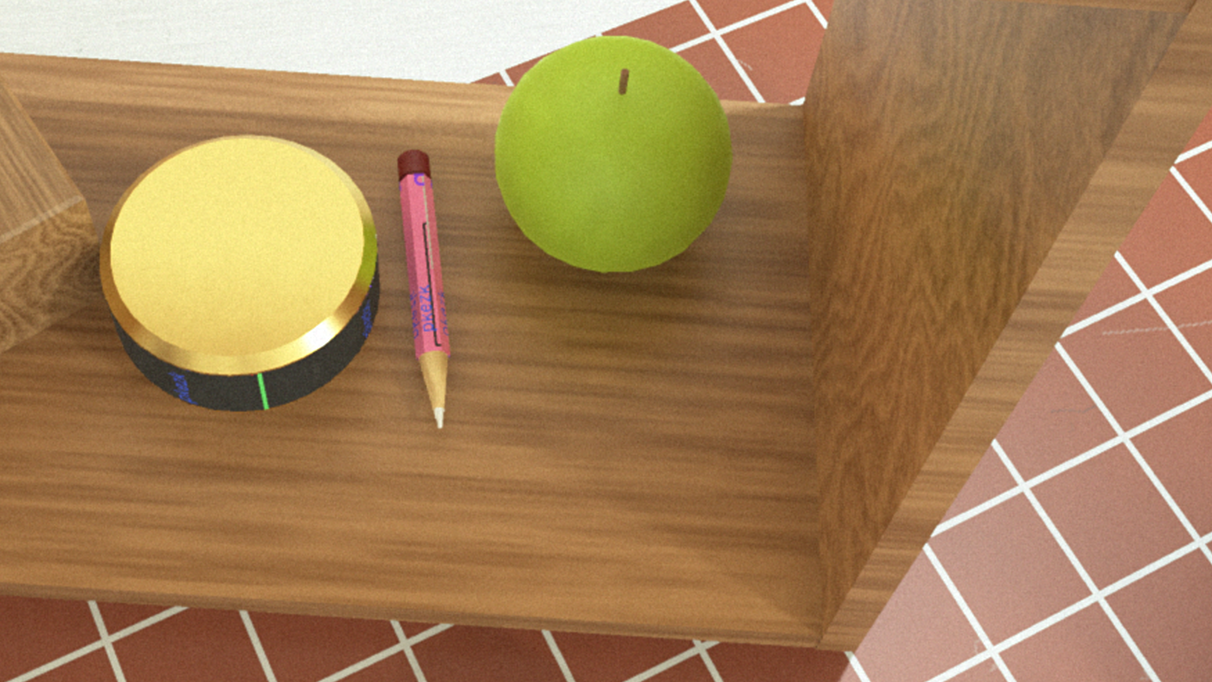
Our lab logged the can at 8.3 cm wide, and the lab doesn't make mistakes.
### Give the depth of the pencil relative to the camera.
around 56.1 cm

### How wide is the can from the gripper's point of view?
8.3 cm

